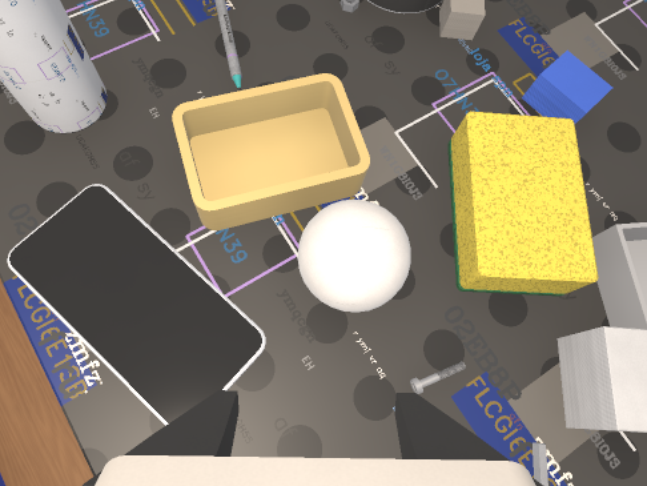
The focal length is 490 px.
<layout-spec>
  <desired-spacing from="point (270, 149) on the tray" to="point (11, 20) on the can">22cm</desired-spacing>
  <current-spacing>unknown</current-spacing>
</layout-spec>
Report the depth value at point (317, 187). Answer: 30.9cm
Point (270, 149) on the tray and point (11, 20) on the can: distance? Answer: 16.3cm
